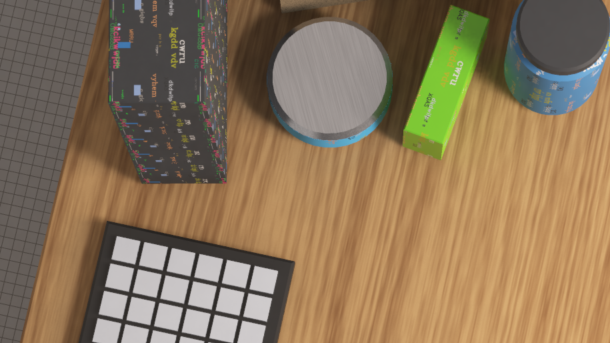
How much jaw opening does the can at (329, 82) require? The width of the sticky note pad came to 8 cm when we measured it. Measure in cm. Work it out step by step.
Distance from the camera: about 211.1 cm
Endpoints: (267, 82), (392, 82)
Span in the image = 392 - 267 = 125 px
Focal length: about 3140 px
Physical span = distance from the camera * span in the image / focal length = 211.1 * 125 / 3140 = 8.4 cm
